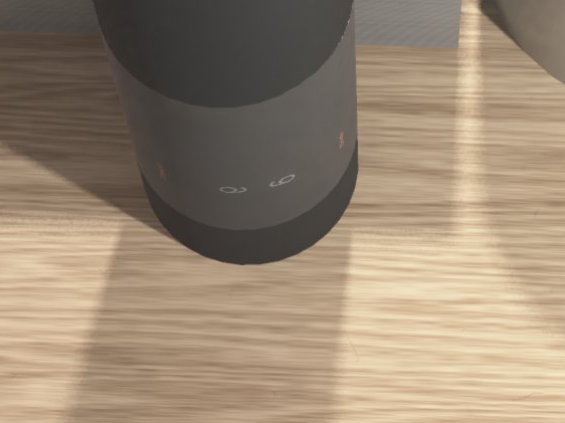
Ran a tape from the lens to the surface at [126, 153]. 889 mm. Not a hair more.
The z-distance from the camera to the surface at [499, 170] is 879 mm.
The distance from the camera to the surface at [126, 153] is 889 mm.
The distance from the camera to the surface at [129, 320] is 863 mm.
